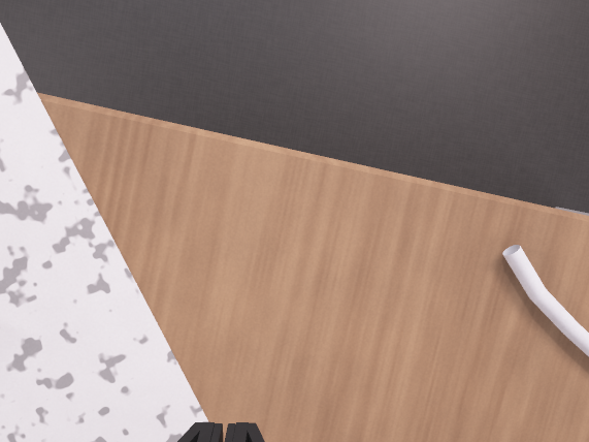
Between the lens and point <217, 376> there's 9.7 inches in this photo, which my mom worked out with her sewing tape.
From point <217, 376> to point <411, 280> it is 3.9 inches.
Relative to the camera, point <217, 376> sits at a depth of 9.7 inches.
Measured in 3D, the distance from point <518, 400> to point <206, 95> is 41.2 inches.
